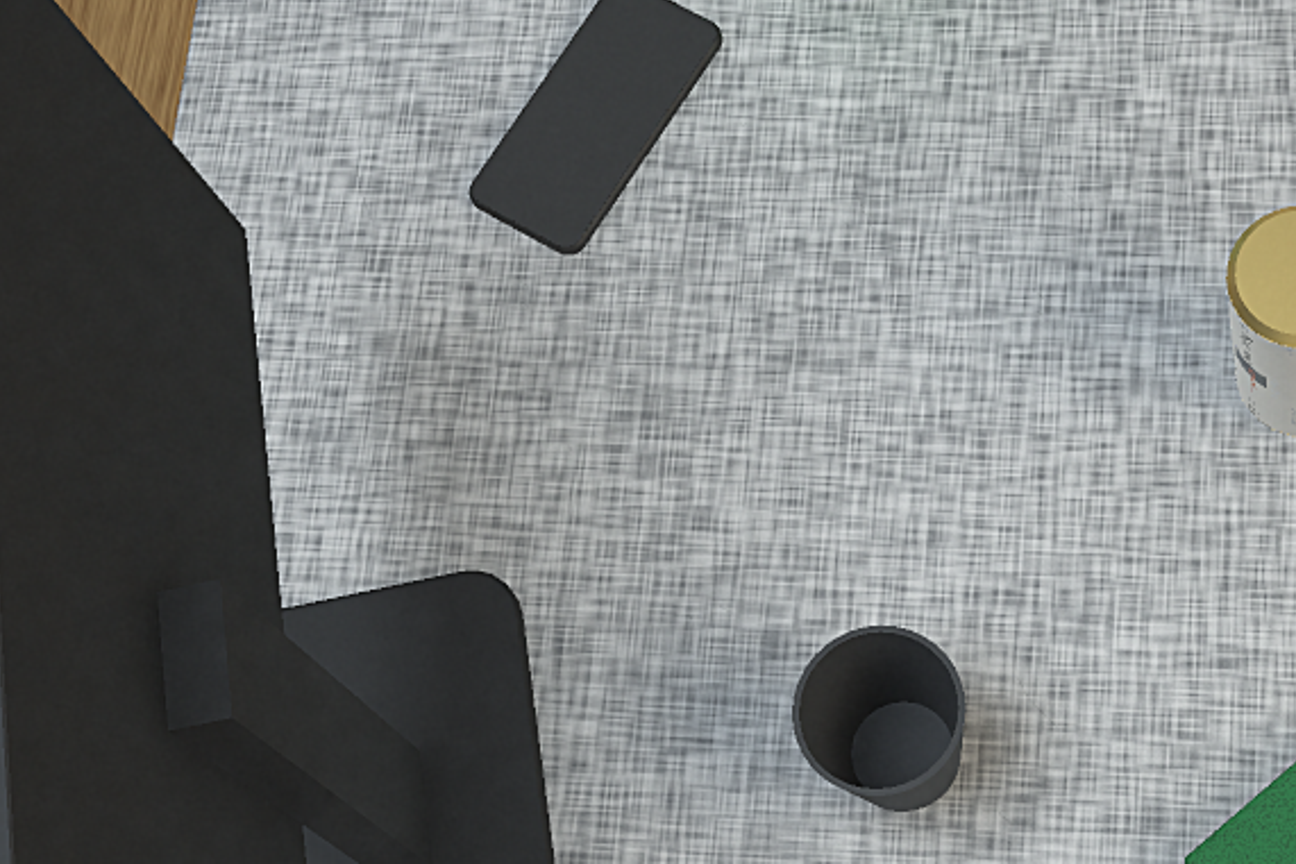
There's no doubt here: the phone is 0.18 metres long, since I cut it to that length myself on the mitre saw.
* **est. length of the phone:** 0.18 metres
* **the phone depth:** 1.94 metres
